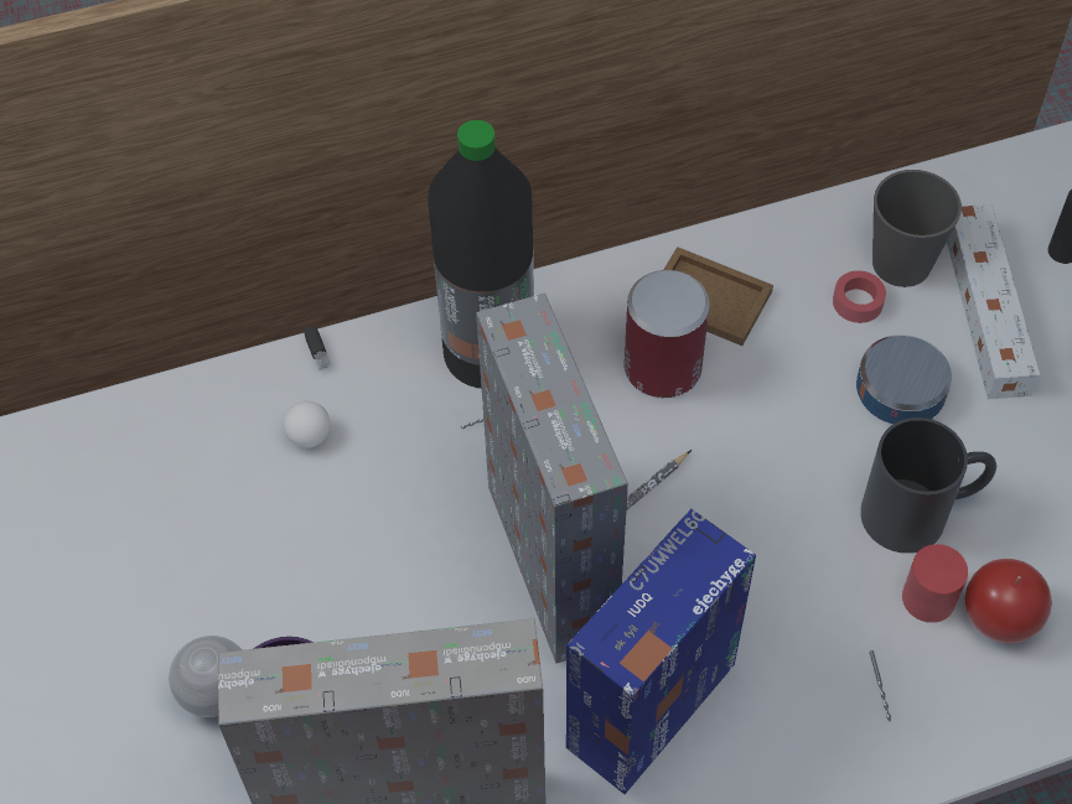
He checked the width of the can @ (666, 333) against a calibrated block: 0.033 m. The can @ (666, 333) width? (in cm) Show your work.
True size = 3.3 cm (as stated)
Answer: 3.3 cm
